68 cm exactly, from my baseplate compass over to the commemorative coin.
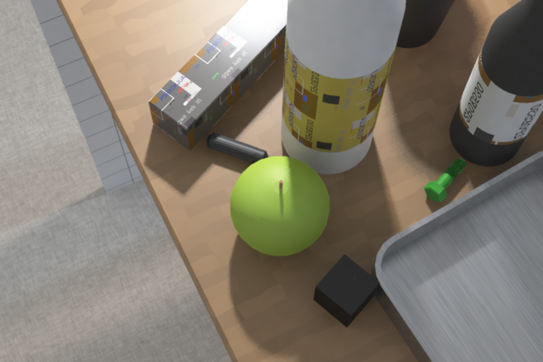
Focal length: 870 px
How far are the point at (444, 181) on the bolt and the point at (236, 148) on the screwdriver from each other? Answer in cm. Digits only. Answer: 16.9
